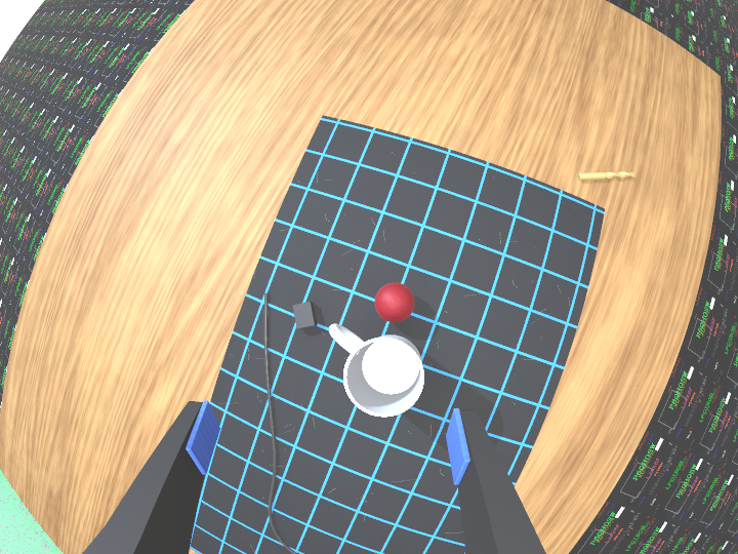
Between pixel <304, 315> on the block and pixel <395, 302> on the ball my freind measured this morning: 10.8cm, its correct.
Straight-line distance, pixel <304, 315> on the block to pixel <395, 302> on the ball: 10.8cm.
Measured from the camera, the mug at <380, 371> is 39.6cm away.
